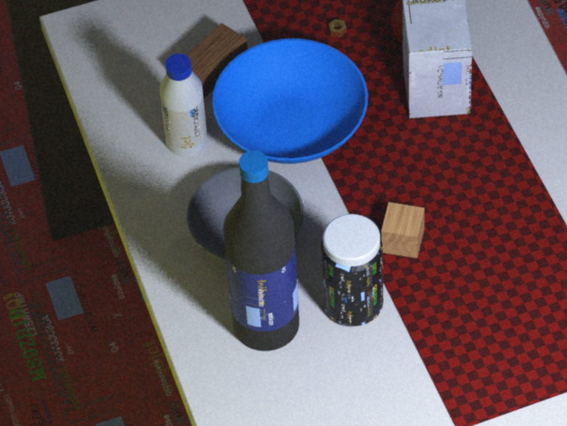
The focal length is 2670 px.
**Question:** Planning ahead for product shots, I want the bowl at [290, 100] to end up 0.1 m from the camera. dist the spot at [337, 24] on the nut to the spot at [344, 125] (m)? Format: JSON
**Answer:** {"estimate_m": 0.17}

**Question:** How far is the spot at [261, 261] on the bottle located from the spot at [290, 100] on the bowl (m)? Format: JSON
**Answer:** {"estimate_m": 0.39}

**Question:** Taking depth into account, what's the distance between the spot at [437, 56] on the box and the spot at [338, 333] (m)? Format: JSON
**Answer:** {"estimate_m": 0.35}

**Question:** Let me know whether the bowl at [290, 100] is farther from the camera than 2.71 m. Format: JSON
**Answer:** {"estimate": true}

